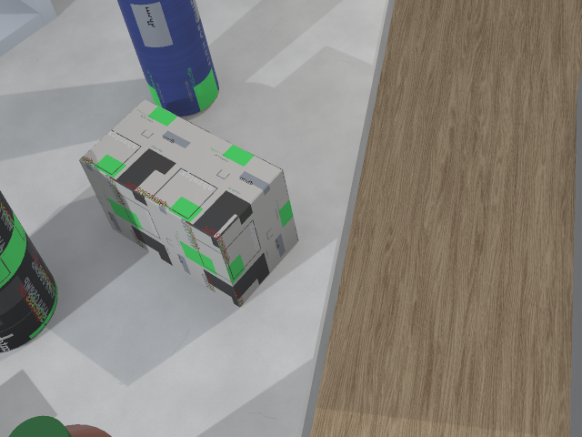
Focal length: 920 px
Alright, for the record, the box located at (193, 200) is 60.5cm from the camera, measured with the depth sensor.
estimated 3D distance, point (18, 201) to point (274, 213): 23.5cm
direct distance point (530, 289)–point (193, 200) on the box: 125.8cm
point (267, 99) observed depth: 77cm
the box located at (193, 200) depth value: 60.5cm
